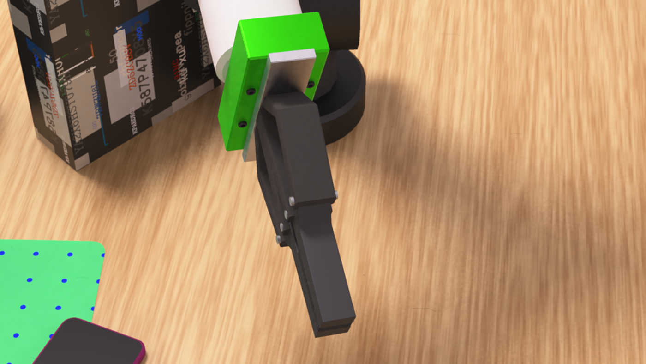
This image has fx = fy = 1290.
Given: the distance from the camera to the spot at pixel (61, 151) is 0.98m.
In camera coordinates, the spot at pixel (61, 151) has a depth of 0.98m.
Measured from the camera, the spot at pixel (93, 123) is 0.96m away.
